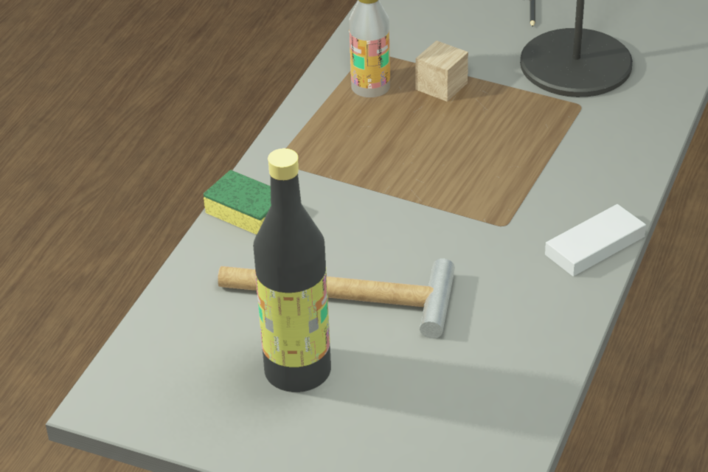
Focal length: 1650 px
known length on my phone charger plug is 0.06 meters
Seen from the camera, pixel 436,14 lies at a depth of 2.41 meters.
